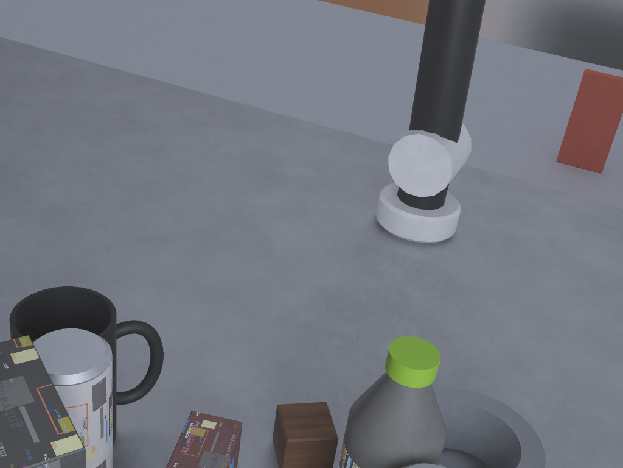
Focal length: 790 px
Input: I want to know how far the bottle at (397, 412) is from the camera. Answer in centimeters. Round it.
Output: 45
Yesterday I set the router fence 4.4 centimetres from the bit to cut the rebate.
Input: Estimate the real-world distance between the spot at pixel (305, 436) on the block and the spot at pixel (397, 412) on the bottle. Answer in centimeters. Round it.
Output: 15
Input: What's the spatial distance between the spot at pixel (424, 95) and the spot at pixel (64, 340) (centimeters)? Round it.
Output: 51
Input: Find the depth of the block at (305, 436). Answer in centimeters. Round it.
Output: 58
